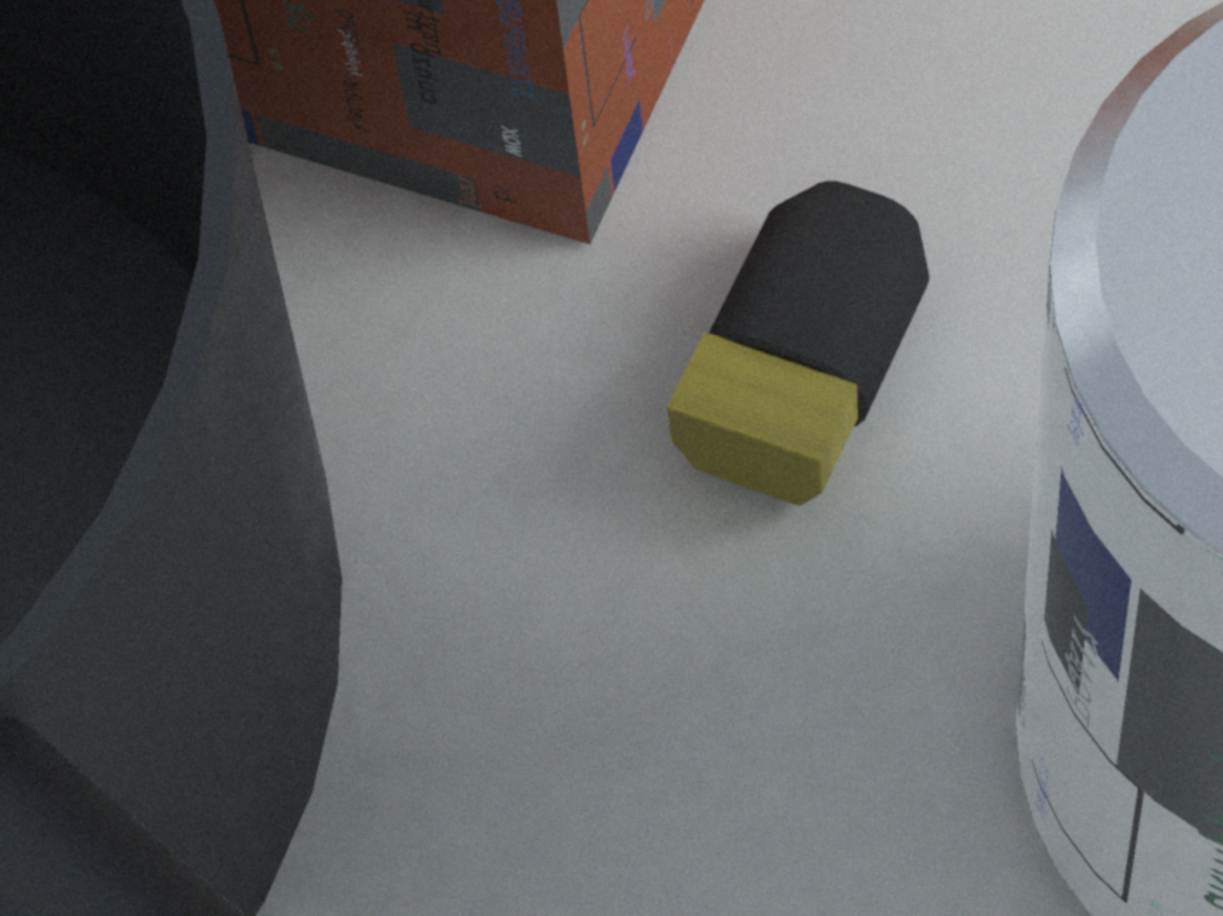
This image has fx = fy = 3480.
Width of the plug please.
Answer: approximately 0.9 in
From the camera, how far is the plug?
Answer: approximately 16.7 in
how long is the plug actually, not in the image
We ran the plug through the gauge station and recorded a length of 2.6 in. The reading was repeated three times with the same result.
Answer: 2.6 in
